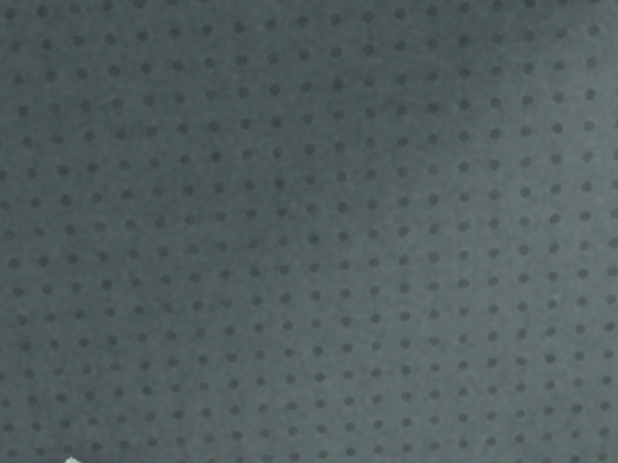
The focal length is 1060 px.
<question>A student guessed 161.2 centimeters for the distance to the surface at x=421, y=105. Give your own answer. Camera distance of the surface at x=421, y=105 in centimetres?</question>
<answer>~30.4 centimeters</answer>
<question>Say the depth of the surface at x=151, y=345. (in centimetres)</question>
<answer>~31.3 centimeters</answer>
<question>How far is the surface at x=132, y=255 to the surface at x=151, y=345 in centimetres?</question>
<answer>~2.9 centimeters</answer>
